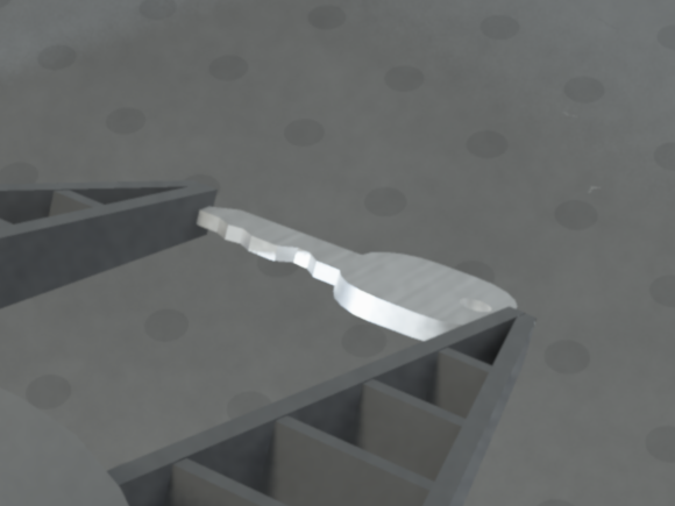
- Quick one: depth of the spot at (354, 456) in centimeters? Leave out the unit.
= 19.8
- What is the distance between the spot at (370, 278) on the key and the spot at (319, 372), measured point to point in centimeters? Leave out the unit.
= 34.3
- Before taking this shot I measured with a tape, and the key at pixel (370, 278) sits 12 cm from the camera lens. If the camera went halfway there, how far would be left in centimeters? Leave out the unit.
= 6
